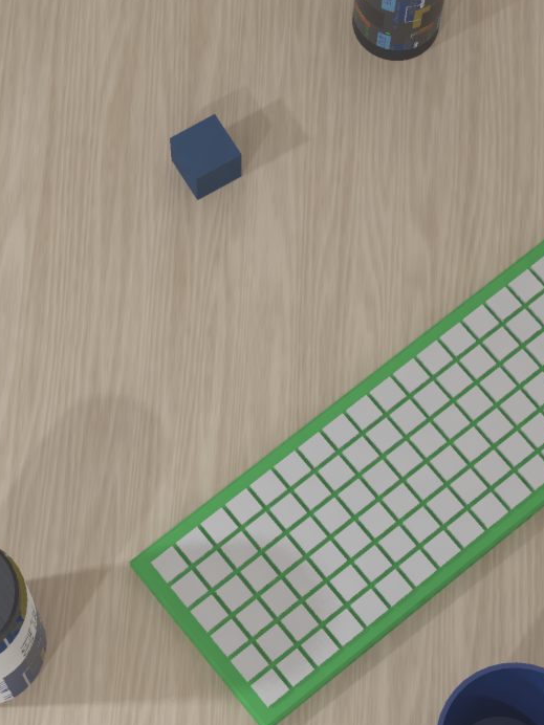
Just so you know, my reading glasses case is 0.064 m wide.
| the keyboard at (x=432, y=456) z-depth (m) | 1.28 |
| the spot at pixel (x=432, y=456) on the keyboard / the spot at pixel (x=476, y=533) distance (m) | 0.06 |
